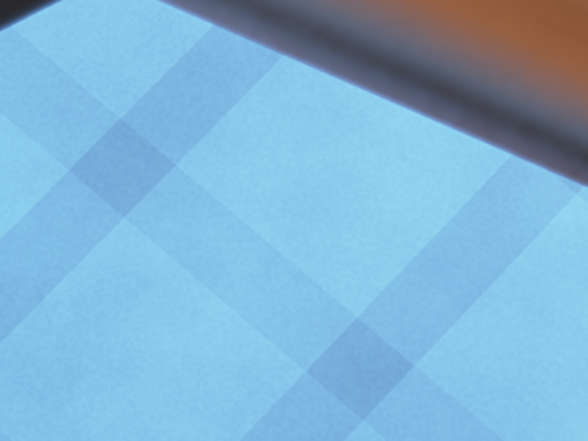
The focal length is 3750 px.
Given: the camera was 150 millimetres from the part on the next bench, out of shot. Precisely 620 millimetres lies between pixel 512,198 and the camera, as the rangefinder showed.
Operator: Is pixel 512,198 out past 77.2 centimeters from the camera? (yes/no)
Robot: no
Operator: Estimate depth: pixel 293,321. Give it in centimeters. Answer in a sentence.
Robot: It's 61.3 centimeters away.
